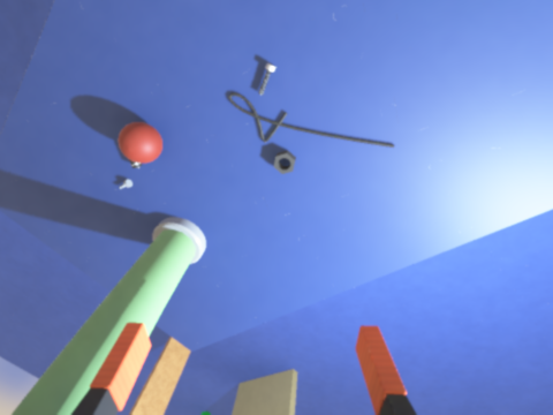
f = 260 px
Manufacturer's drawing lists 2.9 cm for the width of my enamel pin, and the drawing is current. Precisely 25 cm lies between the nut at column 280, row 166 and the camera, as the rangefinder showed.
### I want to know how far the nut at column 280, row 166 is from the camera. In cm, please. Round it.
25 cm

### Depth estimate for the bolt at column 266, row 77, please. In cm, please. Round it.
about 21 cm

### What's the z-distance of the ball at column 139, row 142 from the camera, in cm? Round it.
about 23 cm

